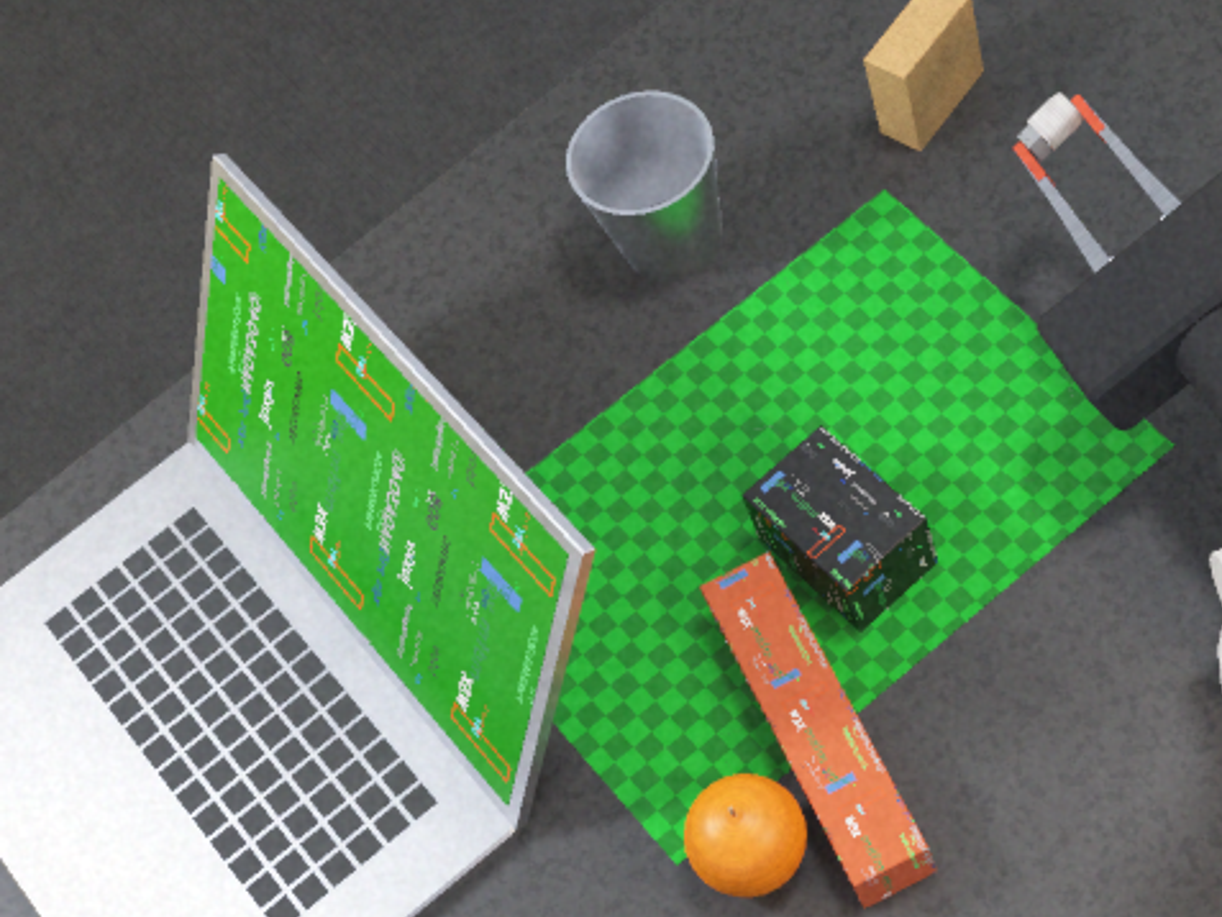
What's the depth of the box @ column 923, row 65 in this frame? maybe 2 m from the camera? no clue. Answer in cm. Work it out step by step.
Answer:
Physical size: about 9.2 cm
Edge pixels: (878, 123), (971, 3)
Apparent size = sqrt((971 - 878)^2 + (123 - 3)^2) = 152 px
Focal length: about 2400 px
Distance = focal length * physical size / apparent size = 2400 * 9.2 / 152 = 145.3 cm
